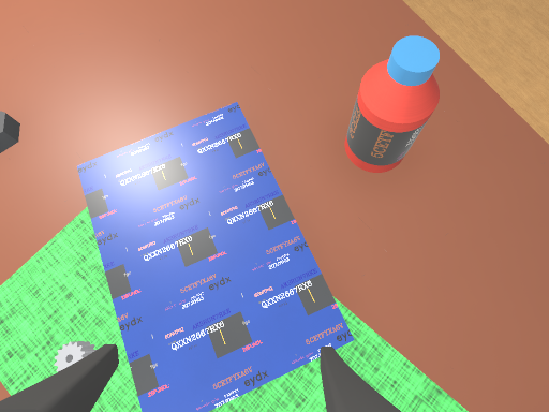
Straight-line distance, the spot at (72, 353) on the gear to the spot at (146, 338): 5.7 centimeters.
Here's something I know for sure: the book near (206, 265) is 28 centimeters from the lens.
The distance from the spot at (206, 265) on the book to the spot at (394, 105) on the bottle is 18.7 centimeters.
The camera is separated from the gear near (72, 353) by 26.1 centimeters.
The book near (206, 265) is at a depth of 28 centimeters.
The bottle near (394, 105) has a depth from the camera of 23.8 centimeters.
